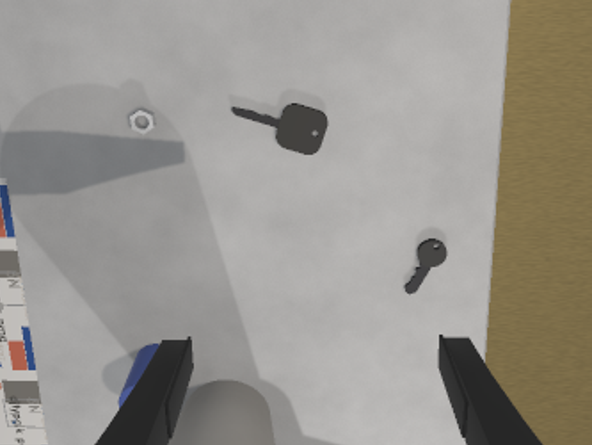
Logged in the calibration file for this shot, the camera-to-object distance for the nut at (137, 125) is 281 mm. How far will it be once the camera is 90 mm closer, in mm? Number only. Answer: 191
